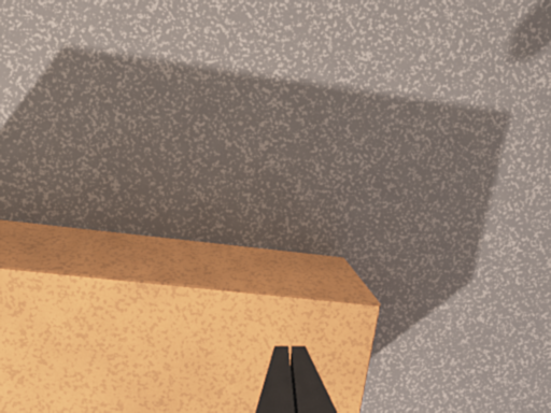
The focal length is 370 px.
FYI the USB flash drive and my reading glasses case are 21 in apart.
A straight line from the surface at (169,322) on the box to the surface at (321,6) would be 7 in long.
